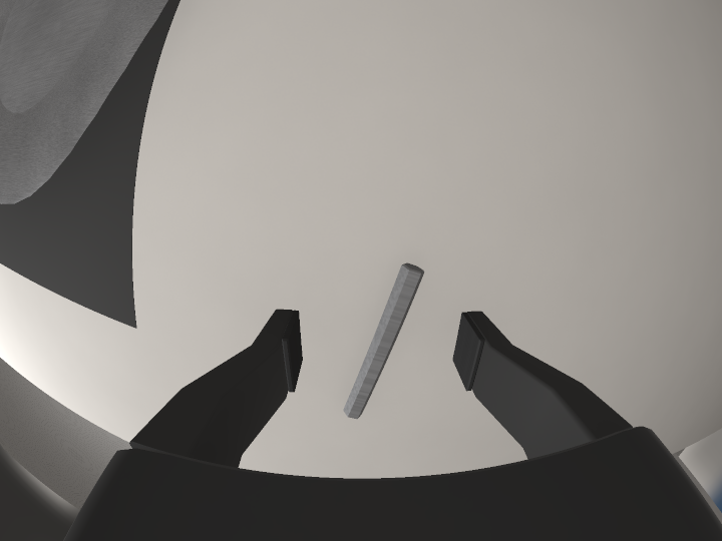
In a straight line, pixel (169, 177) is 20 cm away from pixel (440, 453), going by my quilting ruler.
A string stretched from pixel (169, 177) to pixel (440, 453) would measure 20 cm.
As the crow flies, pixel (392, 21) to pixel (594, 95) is 9 cm.
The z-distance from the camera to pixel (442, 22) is 9 cm.
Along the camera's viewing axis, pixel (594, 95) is 9 cm out.
